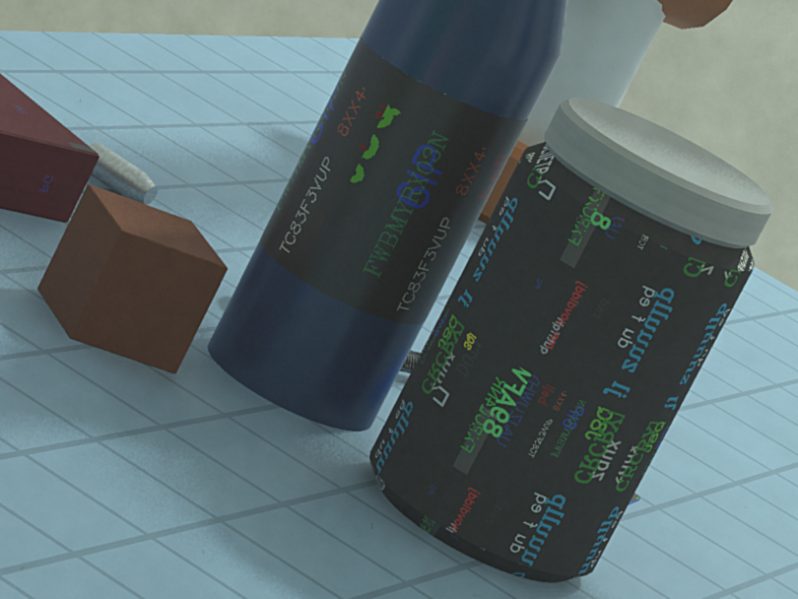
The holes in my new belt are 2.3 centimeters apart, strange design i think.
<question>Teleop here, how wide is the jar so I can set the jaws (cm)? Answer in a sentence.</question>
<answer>The span of the jar from edge to edge is 7.8 centimetres.</answer>
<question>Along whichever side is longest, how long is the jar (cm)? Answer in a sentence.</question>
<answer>The span of the jar along its longest direction is 14.7 centimetres.</answer>
